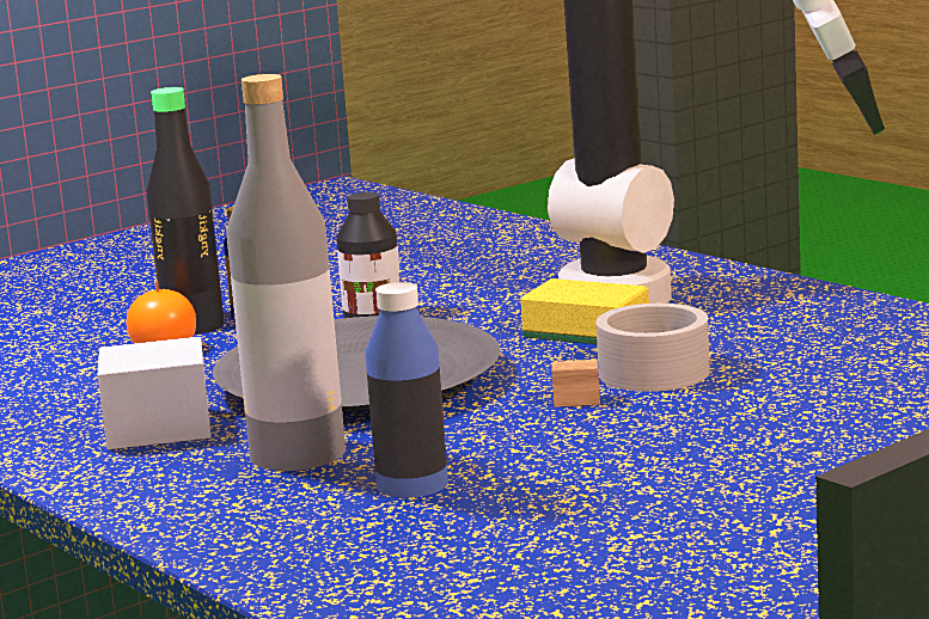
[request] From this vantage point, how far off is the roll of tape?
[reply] About 1.69 m
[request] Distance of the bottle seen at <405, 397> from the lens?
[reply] About 1.49 m
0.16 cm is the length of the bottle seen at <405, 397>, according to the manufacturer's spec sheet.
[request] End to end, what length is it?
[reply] About 0.16 m, going by the photo. Is 0.16 cm a typo?
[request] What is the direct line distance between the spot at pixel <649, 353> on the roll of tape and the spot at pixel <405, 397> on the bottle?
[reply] About 0.28 m
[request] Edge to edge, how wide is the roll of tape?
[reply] About 0.09 m
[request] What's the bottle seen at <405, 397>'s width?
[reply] About 0.05 m
